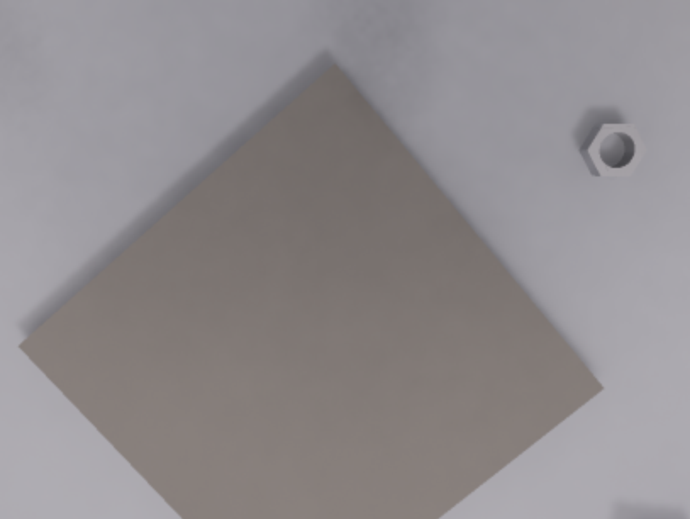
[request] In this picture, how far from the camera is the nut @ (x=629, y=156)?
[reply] approximately 20.5 cm
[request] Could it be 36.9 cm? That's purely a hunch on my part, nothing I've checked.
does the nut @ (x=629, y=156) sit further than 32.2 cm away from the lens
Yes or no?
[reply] no
